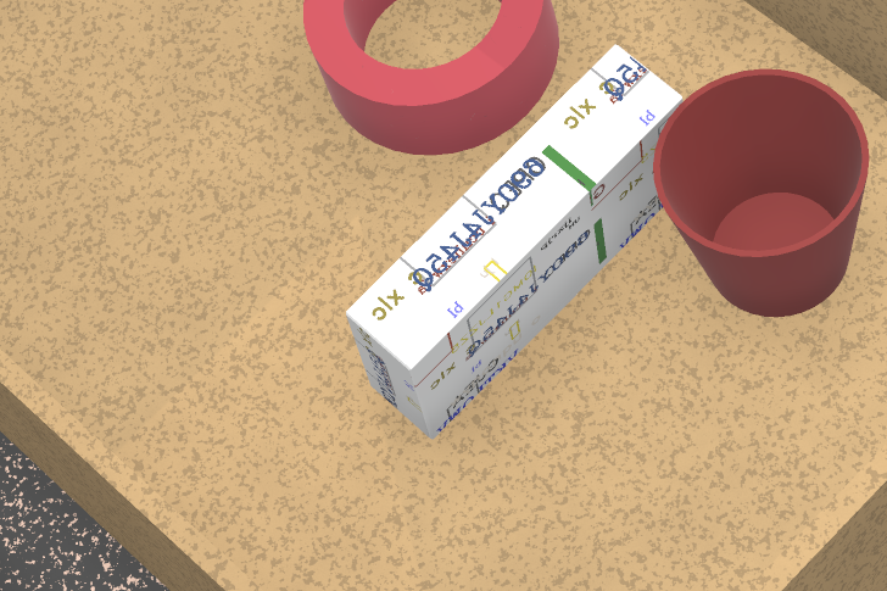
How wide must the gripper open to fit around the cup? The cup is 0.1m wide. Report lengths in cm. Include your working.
Real size: about 10.0 cm (from the question)
So the width is 10.0 cm.
